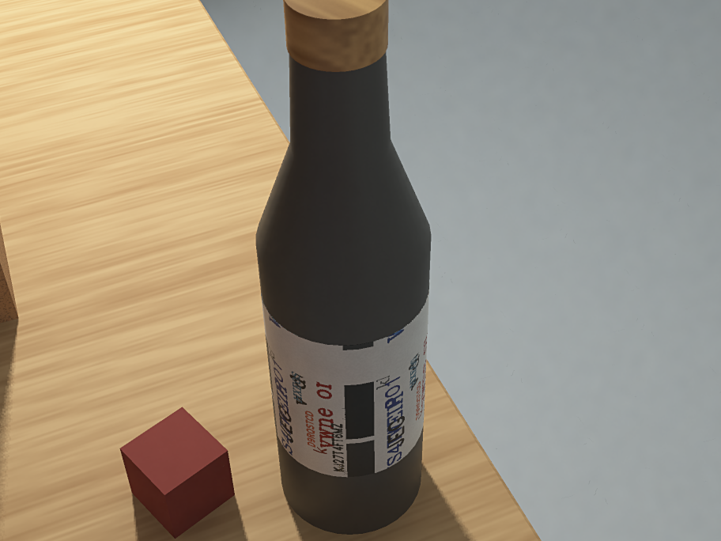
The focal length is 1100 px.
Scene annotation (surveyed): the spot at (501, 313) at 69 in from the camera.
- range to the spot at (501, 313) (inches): 69
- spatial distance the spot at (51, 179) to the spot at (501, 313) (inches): 42.8
